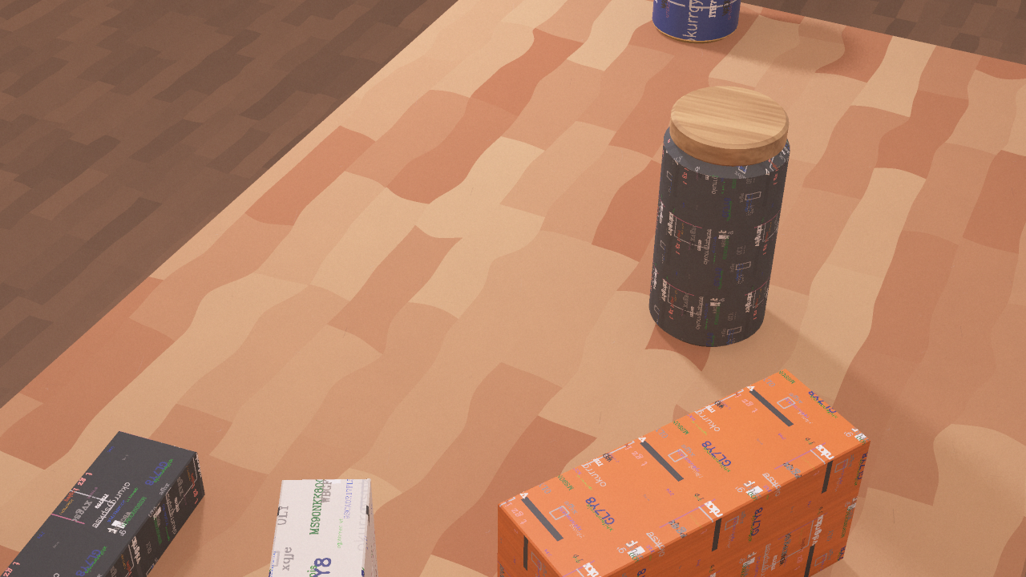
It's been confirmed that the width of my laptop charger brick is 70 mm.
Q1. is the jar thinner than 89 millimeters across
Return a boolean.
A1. true

